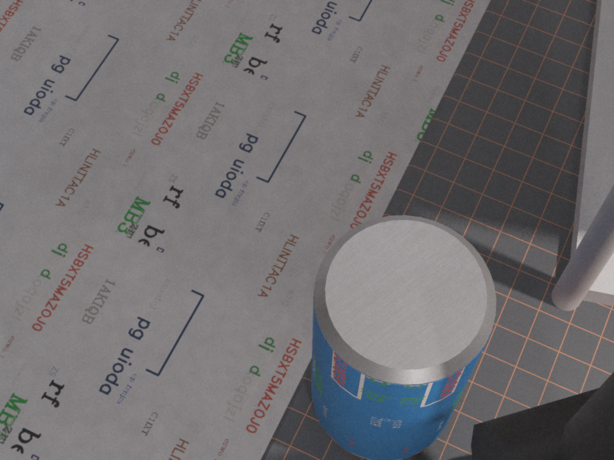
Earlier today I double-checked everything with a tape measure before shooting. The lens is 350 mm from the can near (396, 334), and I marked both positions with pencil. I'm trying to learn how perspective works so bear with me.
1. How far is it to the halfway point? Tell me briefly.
That would be 175 mm.
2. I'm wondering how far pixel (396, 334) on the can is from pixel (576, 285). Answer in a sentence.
The distance from pixel (396, 334) on the can to pixel (576, 285) is 143 mm.
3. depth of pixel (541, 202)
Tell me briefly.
Pixel (541, 202) is at a depth of 511 mm.
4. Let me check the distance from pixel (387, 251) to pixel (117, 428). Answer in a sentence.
A straight line from pixel (387, 251) to pixel (117, 428) would be 855 mm long.
